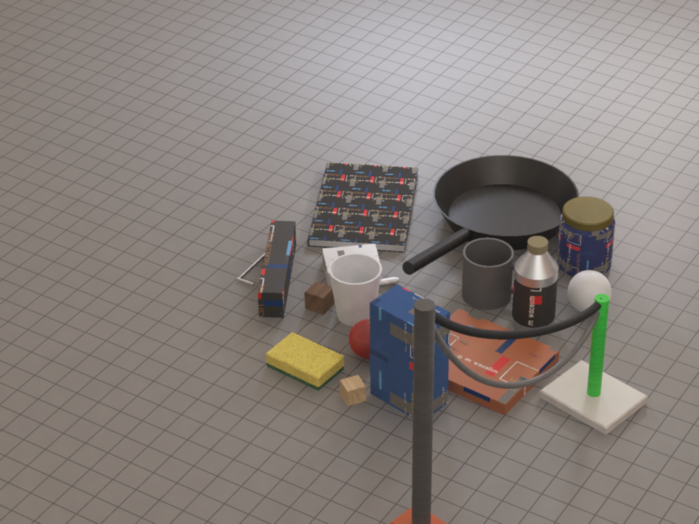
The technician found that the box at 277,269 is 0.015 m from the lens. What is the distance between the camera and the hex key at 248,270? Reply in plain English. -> 2.87 m or so.
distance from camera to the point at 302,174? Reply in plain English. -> Looks like 3.1 m.
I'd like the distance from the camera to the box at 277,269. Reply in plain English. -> About 2.79 m, going by the photo. Is 0.015 m a typo?
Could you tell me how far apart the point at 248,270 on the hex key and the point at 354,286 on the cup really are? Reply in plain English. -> The distance is about 0.24 m.
